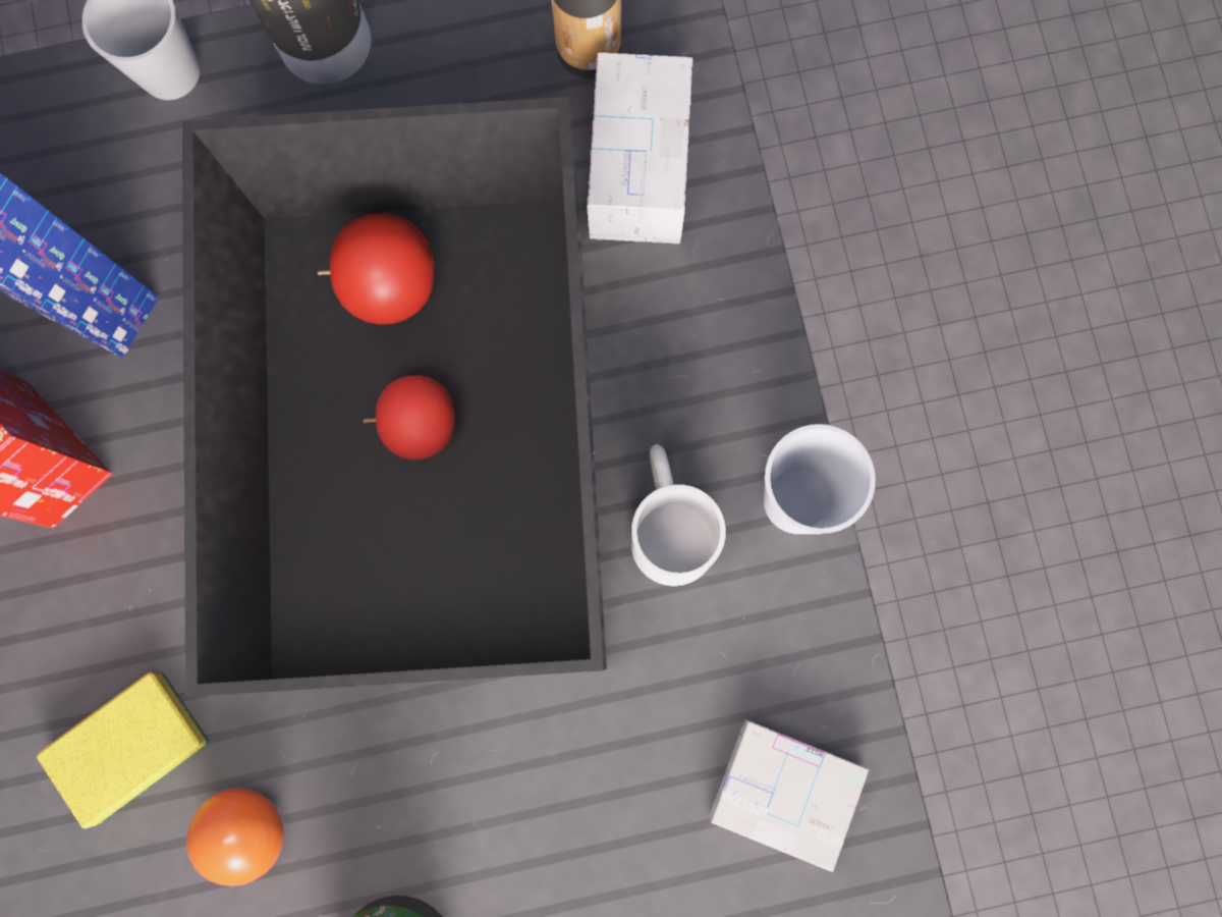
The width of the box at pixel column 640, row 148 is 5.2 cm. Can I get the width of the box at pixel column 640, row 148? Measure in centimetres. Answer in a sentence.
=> Edge to edge, the box at pixel column 640, row 148 spans 5.2 cm.
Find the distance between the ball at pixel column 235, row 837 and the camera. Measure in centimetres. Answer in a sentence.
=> The z-distance from the camera to the ball at pixel column 235, row 837 is 62.8 cm.
